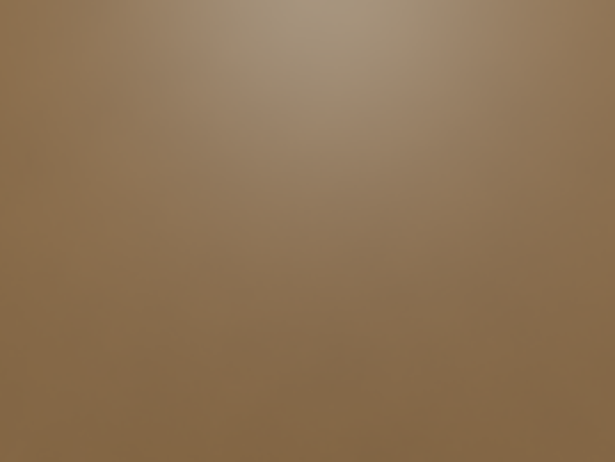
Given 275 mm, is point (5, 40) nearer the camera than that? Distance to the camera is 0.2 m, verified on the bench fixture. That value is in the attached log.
yep
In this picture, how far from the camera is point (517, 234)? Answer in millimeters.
192 mm
